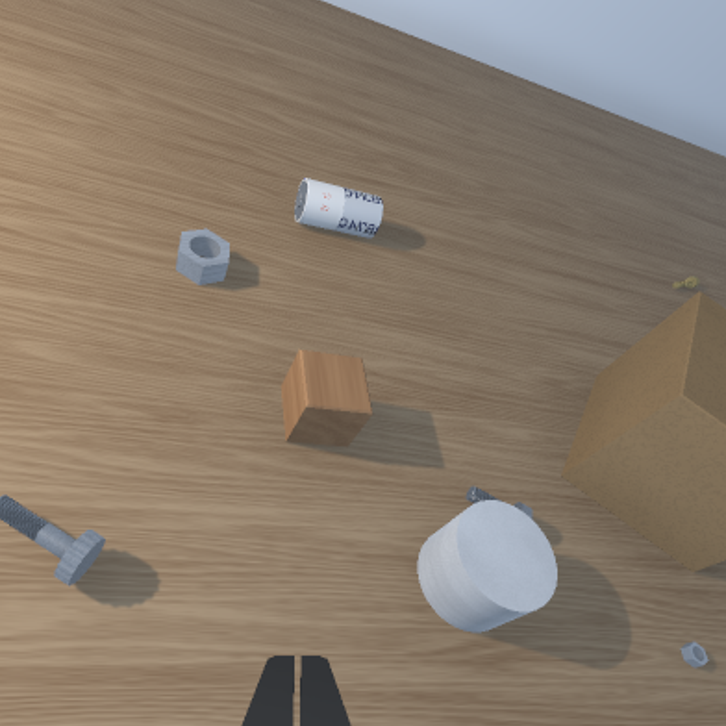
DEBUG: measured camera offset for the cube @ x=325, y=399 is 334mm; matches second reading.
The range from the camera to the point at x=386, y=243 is 531mm.
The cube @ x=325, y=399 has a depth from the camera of 334mm.
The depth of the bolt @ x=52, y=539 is 248mm.
